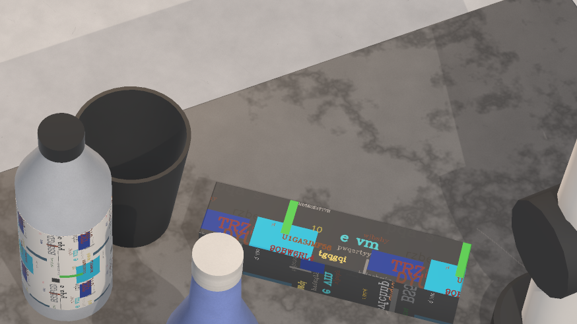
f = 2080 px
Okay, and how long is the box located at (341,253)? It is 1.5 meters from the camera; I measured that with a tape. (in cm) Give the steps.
Depth ≈ 150.0 cm (from the question)
Endpoints: (203, 220), (462, 285)
Apparent span = sqrt((462 - 203)^2 + (285 - 220)^2) = 267 px
Actual span = depth * apparent span / focal length = 150.0 * 267 / 2080 = 19.3 cm
